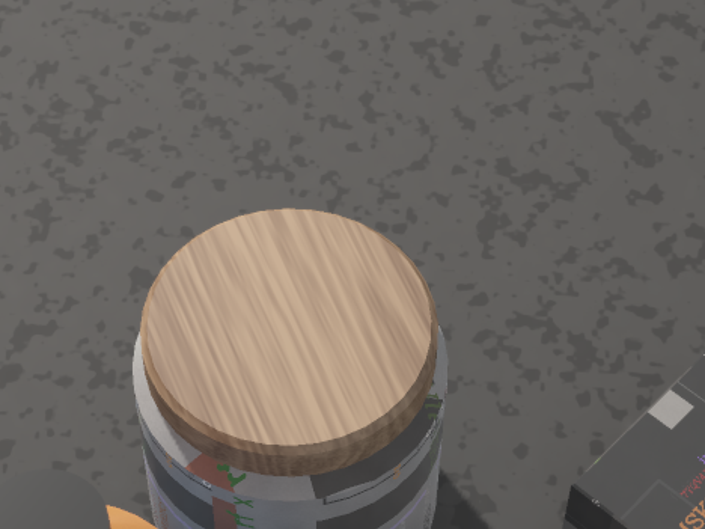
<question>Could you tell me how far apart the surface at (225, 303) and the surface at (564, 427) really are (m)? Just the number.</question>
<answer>0.145</answer>
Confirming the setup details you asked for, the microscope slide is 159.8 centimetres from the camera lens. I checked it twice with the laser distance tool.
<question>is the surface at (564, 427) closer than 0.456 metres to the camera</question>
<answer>No.</answer>
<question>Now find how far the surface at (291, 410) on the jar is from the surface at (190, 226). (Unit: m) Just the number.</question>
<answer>0.171</answer>
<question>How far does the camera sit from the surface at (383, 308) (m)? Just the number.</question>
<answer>0.553</answer>
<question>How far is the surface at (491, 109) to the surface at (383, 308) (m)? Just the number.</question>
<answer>0.188</answer>
